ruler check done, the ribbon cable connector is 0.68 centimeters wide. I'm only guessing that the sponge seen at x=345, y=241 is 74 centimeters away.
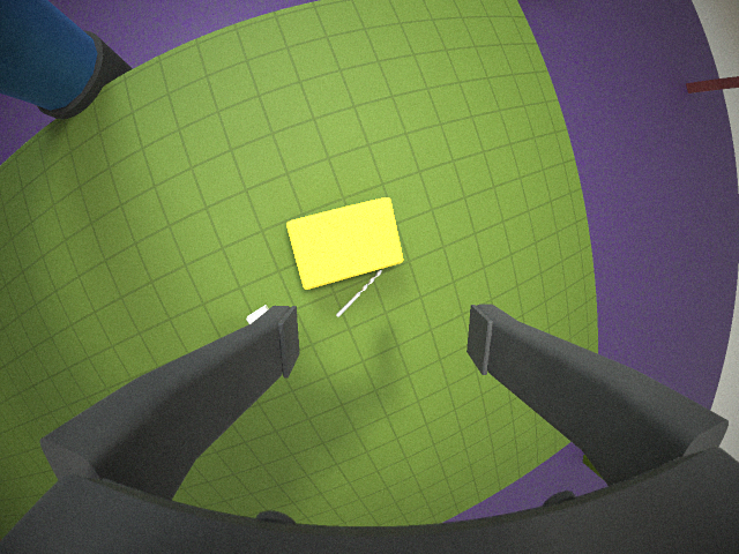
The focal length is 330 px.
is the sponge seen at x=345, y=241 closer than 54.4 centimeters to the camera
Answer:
Yes
